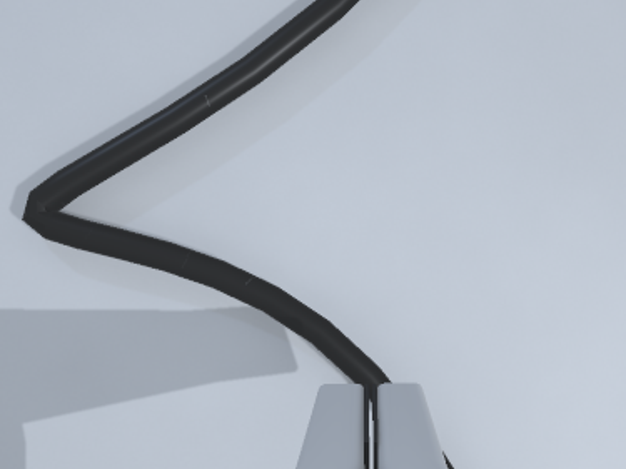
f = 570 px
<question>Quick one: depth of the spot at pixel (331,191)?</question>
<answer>5.6 inches</answer>
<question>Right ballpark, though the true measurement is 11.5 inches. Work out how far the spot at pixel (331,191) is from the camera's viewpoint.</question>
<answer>11.5 inches</answer>
